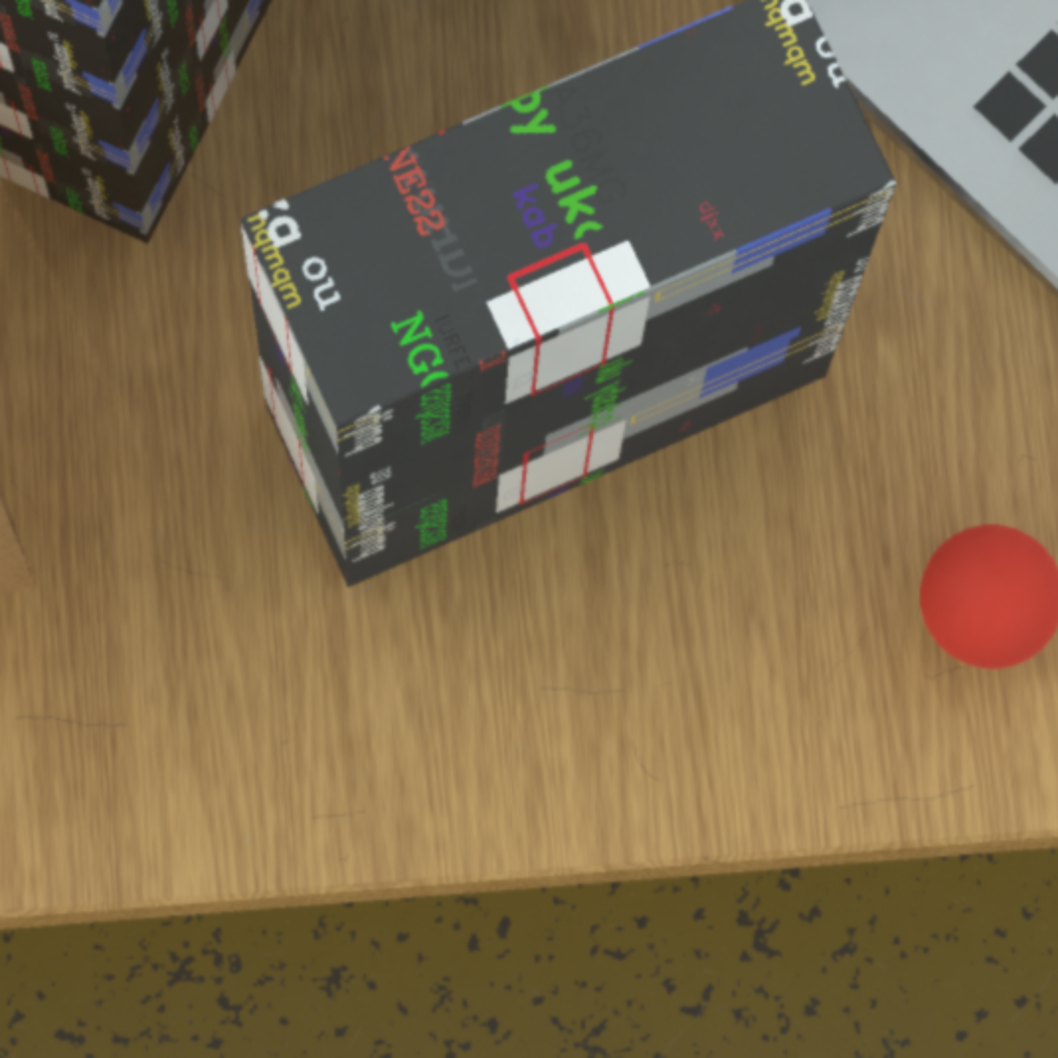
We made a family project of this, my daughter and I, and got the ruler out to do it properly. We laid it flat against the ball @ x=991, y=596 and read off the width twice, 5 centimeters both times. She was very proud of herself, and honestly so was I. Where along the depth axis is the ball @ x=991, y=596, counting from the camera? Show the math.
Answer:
True size ≈ 5.0 cm (given)
Endpoints: (941, 545), (1043, 647)
Size in the image = √((1043 - 941)² + (647 - 545)²) = 144 px
Focal length ≈ 4810 px
Depth = focal length · true size / size in the image = 4810 · 5.0 / 144 = 167.0 cm
